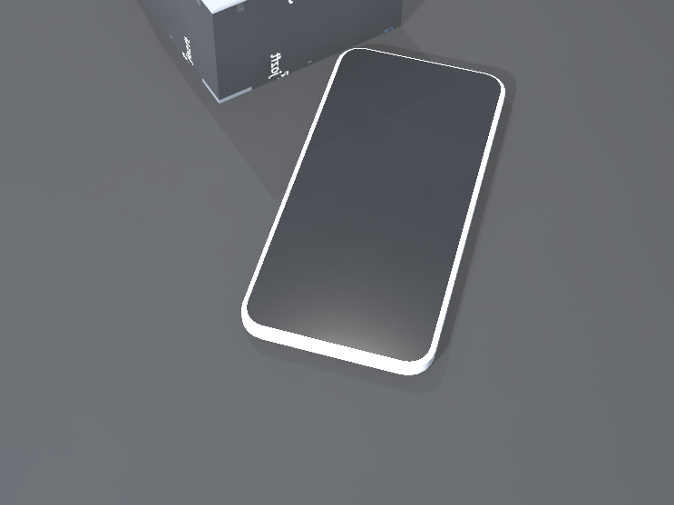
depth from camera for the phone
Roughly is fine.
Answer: 52 centimeters
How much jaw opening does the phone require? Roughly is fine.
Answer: 8 centimeters
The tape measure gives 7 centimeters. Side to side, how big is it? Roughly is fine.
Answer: 7 centimeters
